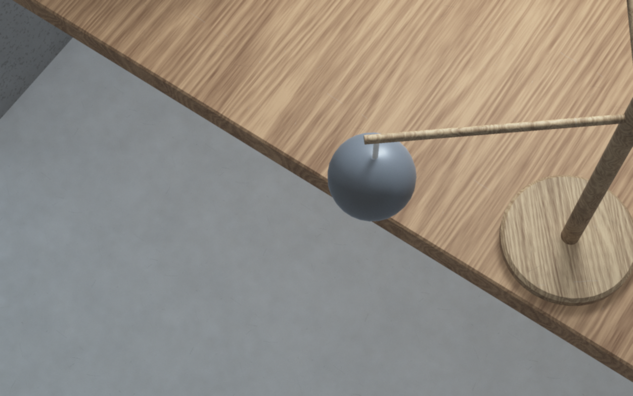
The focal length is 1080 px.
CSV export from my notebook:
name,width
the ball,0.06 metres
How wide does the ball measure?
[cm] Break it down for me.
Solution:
Actual size ≈ 6.0 cm (from the question)
Answer: 6.0 cm
